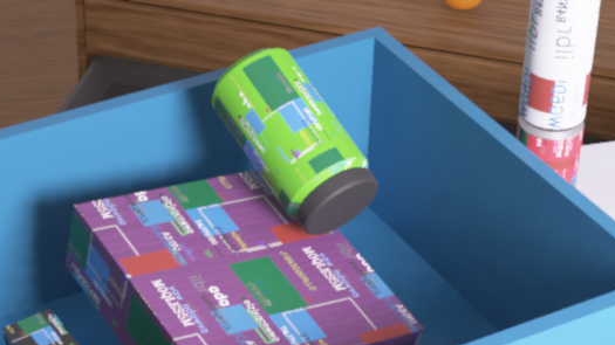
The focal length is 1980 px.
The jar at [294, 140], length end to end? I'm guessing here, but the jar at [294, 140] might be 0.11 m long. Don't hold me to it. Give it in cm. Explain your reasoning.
Depth ≈ 149.1 cm
Edge pixels: (237, 61), (350, 219)
Size in the image = √((350 − 237)² + (219 − 61)²) = 194 px
Actual size = depth × size in the image / focal length = 149.1 × 194 / 1980 = 14.6 cm
